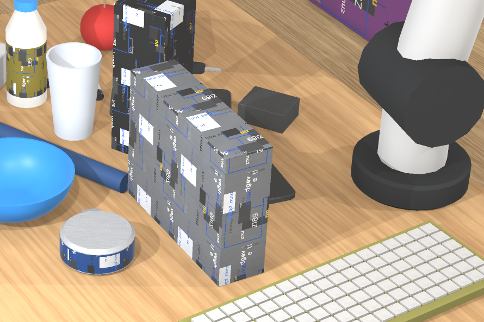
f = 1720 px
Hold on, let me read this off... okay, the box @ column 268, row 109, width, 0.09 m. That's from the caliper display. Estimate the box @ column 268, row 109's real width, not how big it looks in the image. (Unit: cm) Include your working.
Actual size ≈ 9.0 cm (from the question)
So the width is 9.0 cm.
